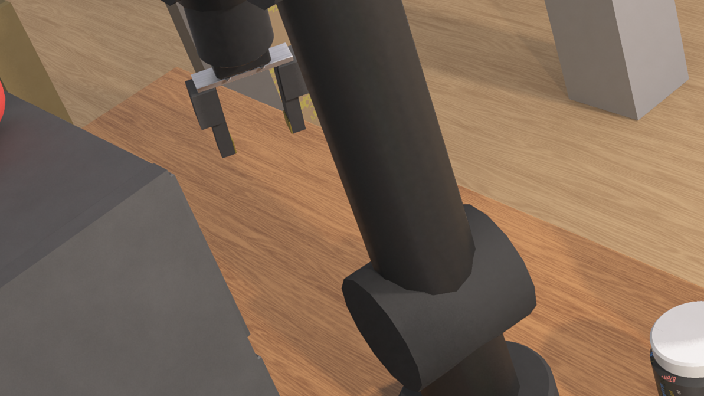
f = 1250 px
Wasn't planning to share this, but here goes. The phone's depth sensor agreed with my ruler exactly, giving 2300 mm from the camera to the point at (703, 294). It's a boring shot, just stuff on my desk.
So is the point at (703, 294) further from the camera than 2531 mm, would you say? no
